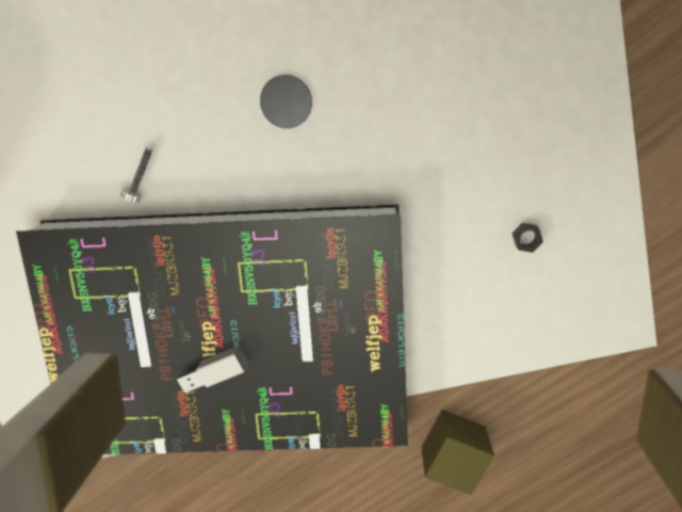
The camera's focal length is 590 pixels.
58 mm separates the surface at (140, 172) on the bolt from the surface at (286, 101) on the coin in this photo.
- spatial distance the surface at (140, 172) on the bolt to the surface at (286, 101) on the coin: 58 mm
